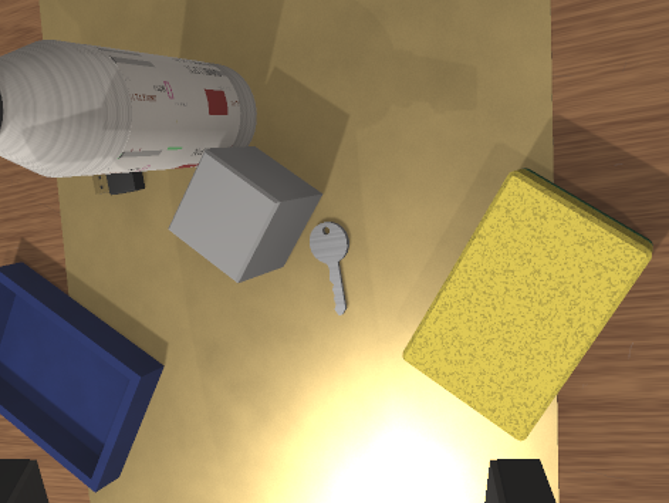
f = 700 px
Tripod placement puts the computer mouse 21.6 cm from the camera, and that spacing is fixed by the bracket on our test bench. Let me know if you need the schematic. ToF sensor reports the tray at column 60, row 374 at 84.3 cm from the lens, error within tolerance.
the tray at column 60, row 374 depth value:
84.3 cm
